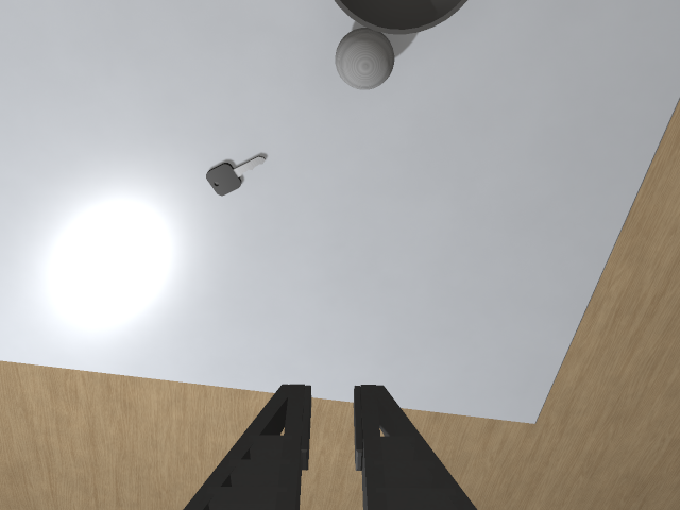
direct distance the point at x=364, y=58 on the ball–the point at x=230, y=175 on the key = 145 mm
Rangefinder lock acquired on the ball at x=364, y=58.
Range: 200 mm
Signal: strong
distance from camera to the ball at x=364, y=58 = 200 mm
